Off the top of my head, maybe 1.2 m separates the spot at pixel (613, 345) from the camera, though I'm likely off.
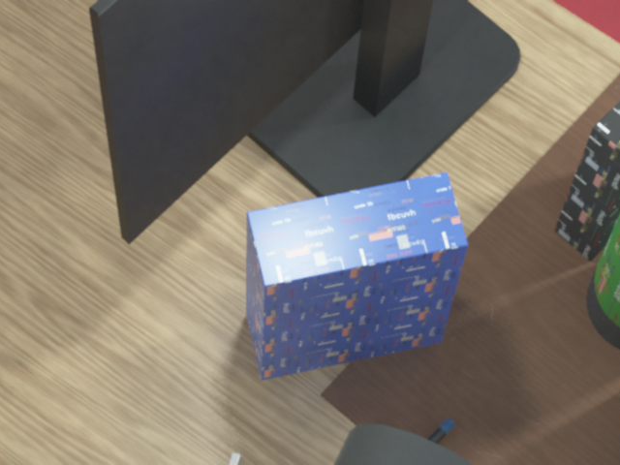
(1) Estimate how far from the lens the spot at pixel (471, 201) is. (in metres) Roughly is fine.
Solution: 1.6 m.
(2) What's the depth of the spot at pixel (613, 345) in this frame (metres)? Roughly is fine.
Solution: 1.6 m.
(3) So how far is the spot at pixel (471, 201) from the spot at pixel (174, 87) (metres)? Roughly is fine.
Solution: 0.4 m.
